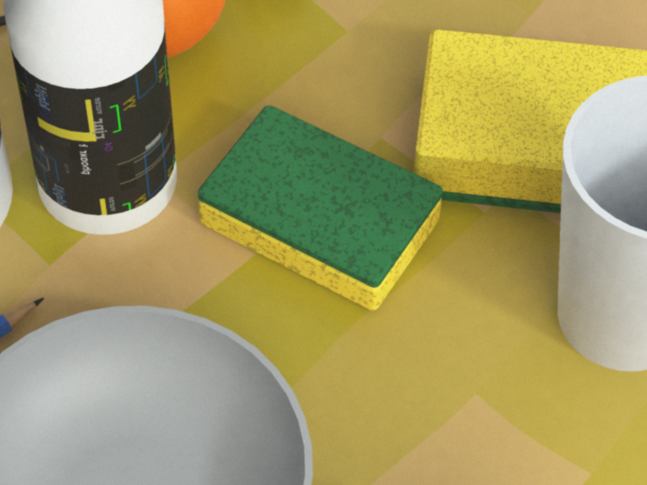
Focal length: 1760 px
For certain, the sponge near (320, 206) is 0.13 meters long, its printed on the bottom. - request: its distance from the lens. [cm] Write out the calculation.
Physical size = 13.0 cm (your figure)
Edge pixels: (225, 156), (415, 253)
Size in the image = √((415 - 225)² + (253 - 156)²) = 213 px
Depth = focal length × physical size / size in the image = 1760 × 13.0 / 213 = 107.4 cm
